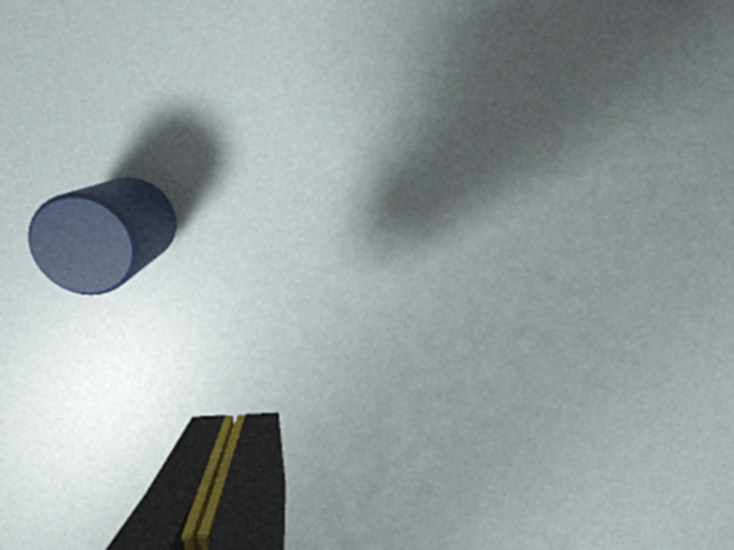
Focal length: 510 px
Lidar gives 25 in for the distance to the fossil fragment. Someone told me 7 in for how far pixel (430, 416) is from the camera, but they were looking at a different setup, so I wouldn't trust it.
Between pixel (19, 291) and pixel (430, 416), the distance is 6 in.
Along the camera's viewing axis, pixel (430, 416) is 8 in out.
